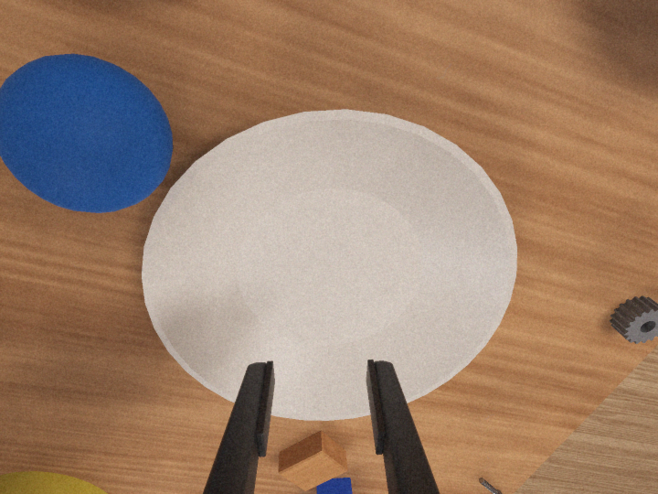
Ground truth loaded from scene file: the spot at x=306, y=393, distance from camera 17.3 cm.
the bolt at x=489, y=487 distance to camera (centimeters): 24.5
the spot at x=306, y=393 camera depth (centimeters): 17.3
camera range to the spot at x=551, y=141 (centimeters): 13.8
